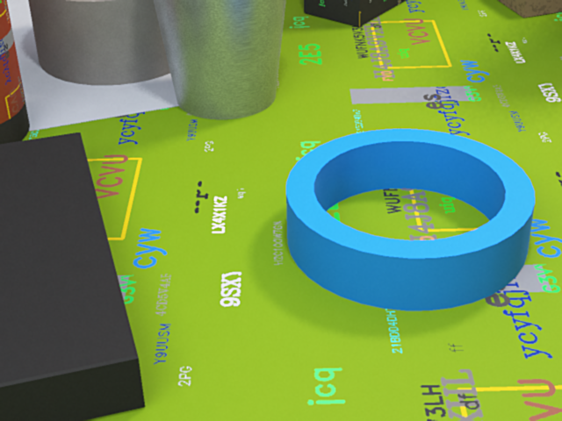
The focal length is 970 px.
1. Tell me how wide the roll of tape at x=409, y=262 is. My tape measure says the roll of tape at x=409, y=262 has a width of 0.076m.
0.076m
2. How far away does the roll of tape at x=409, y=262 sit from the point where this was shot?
0.283m from the camera.
